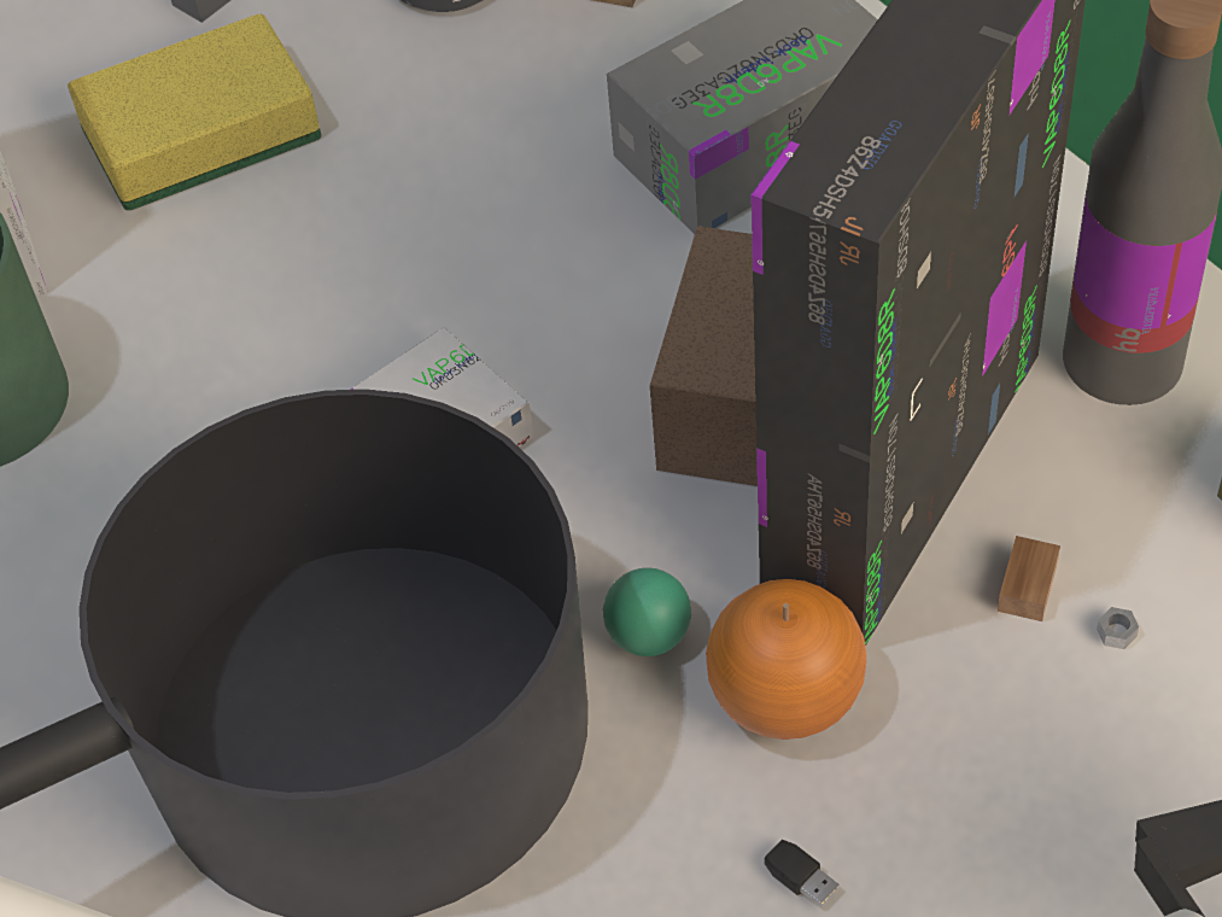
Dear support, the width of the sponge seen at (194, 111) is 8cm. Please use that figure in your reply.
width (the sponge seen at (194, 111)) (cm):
8
